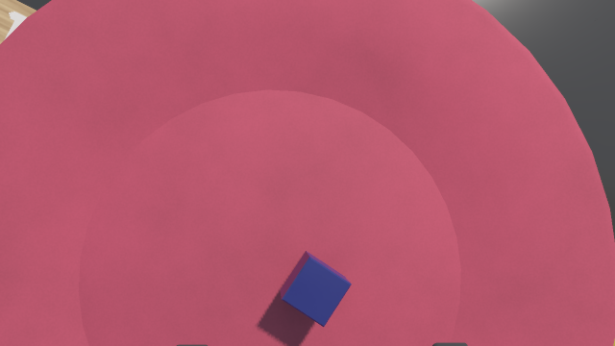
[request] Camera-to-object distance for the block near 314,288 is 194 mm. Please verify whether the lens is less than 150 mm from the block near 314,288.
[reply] no
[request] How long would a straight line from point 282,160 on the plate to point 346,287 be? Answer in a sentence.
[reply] The vector from point 282,160 on the plate to point 346,287 has a length of 57 mm.
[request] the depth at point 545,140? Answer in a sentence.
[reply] Point 545,140 sits 208 mm from the camera.
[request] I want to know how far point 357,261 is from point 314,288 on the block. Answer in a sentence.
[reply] The segment joining point 314,288 on the block and point 357,261 has a length of 28 mm.
